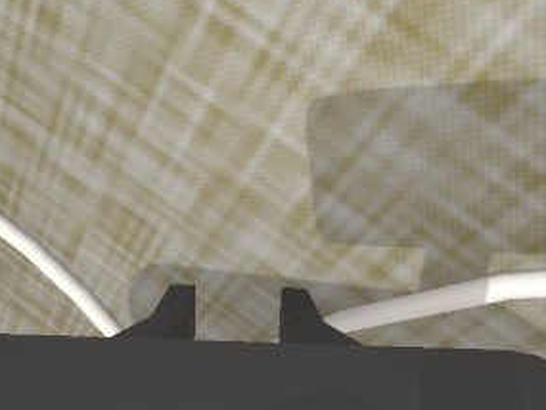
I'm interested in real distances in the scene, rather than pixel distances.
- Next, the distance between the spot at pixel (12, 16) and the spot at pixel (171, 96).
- 5.3cm
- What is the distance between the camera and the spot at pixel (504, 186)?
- 10.9cm
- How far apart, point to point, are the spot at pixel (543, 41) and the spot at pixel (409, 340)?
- 8.8cm
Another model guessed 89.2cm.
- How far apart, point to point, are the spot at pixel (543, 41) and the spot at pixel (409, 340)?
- 8.8cm
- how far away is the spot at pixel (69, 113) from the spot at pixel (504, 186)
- 12.2cm
